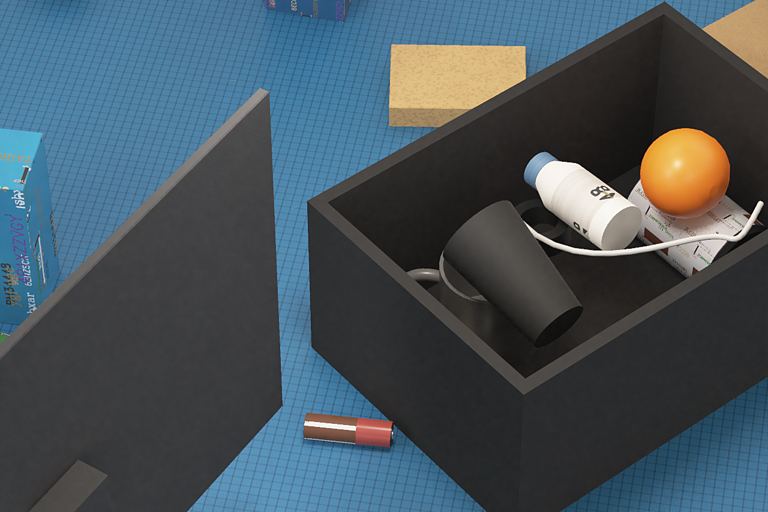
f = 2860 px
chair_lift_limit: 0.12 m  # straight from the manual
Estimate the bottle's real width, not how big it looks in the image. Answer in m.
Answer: approximately 0.04 m
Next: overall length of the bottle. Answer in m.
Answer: approximately 0.11 m
